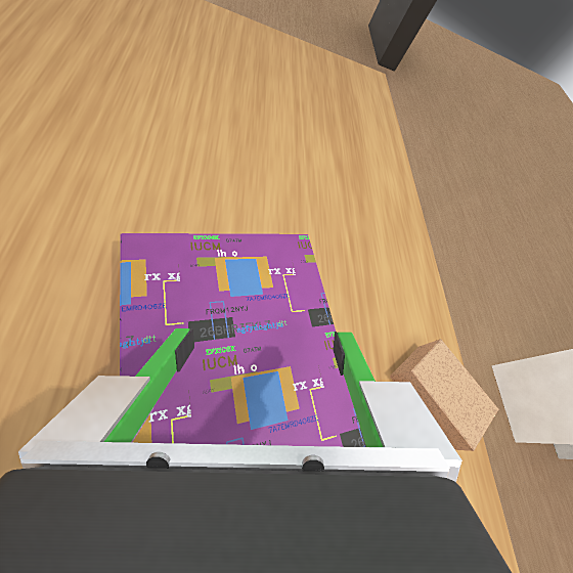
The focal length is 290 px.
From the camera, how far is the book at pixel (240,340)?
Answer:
18.5 centimetres, roughly.
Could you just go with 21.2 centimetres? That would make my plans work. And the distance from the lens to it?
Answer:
About 18.5 centimetres from the camera.
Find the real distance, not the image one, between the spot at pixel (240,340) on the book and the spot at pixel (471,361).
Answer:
Somewhere around 157.5 centimetres.
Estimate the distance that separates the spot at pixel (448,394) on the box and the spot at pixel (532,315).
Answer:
It's about 202.2 centimetres.
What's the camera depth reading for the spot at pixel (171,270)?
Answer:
About 19.1 centimetres.
